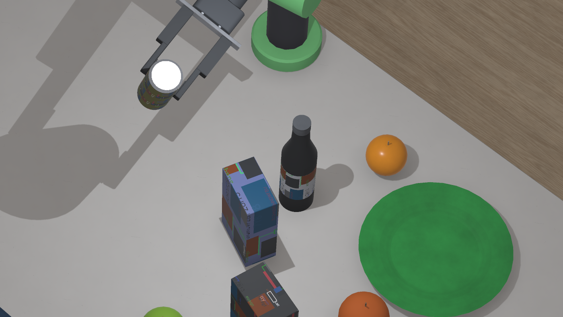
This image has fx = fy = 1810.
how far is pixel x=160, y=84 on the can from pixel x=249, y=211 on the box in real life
0.29 m

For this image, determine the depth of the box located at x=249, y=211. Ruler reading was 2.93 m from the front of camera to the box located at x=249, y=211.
2.93 m

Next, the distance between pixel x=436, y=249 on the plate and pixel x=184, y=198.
0.44 m

